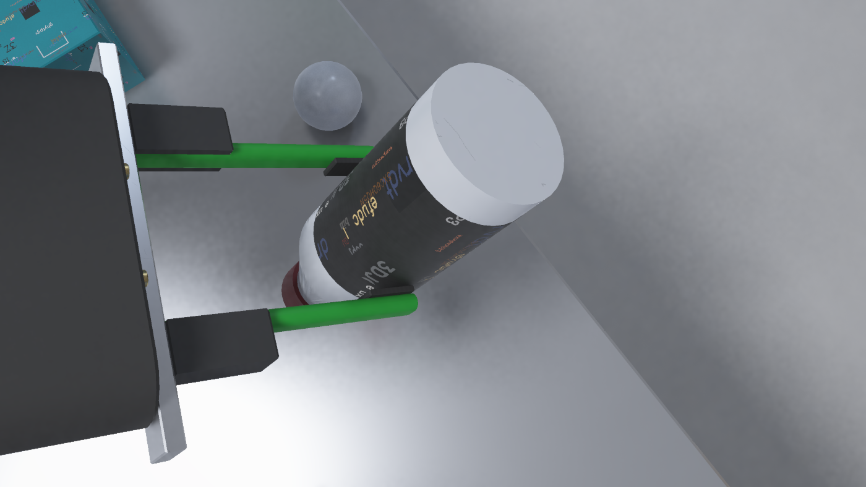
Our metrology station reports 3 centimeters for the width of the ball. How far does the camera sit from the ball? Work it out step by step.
Actual span ~ 3.0 cm (your figure)
Endpoints: (293, 95), (361, 95)
Apparent span = 361 - 293 = 68 px
Focal length ~ 770 px
Depth = focal length * actual span / apparent span = 770 * 3.0 / 68 = 34.0 cm
